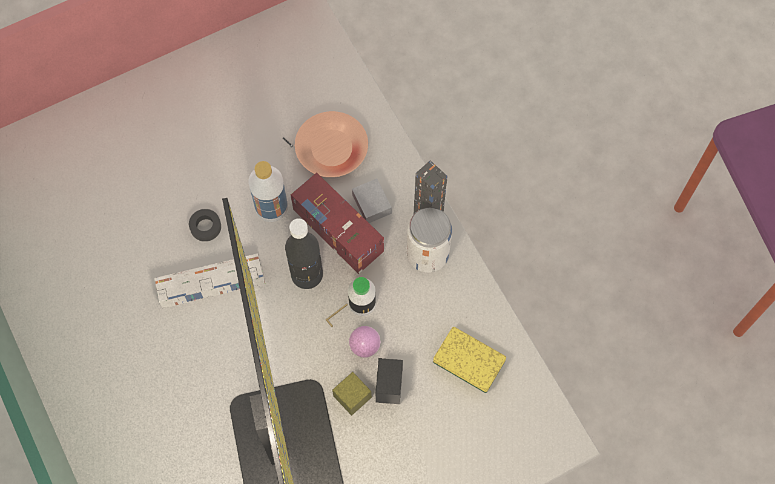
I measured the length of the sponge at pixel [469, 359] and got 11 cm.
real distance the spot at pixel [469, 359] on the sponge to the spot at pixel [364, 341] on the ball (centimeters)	19
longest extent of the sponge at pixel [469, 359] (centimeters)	11
